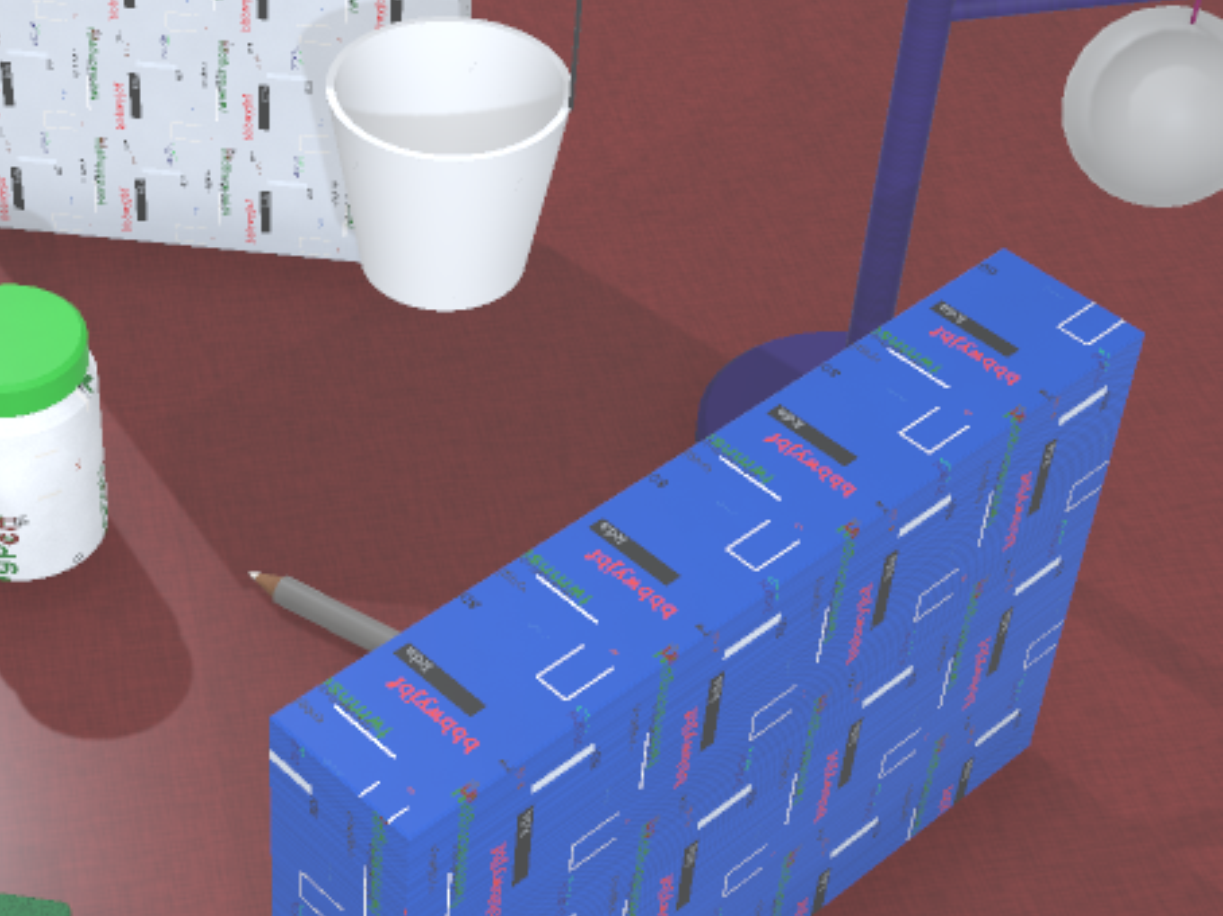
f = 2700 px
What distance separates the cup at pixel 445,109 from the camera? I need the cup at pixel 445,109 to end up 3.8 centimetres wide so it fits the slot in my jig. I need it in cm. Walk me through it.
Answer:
True size: about 7.3 cm
Edges: (340, 162), (553, 162)
Size in pixels = 553 - 340 = 213 px
Depth = focal length * true size / size in pixels = 2700 * 7.3 / 213 = 92.5 cm
